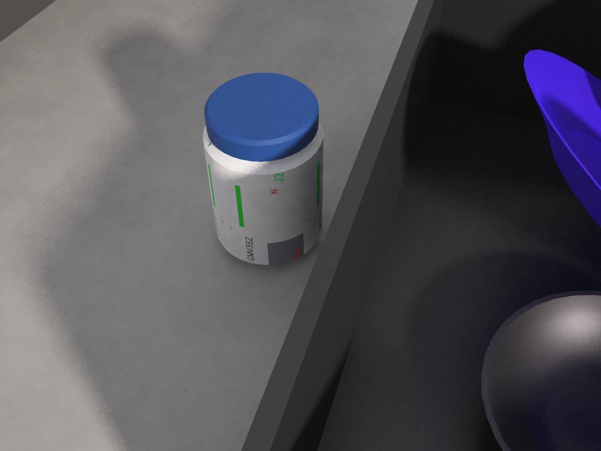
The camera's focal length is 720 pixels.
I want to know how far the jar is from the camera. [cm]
Looks like 38 cm.
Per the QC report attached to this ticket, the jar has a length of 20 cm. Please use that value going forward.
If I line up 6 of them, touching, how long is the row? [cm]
That would be 120 cm.
